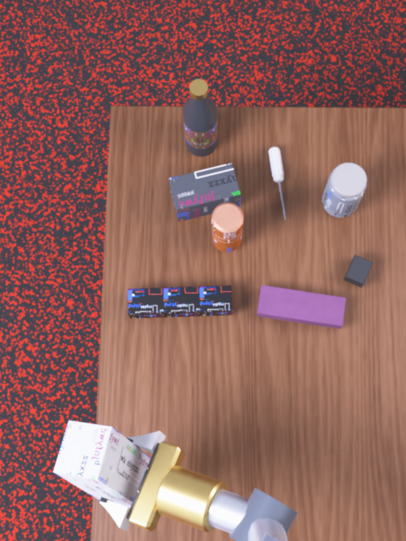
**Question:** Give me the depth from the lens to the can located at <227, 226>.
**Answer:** 144.6cm

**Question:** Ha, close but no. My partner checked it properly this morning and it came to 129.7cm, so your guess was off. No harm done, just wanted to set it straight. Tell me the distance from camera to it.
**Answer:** 129.7cm

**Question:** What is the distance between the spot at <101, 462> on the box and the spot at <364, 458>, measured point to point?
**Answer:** 46.7cm

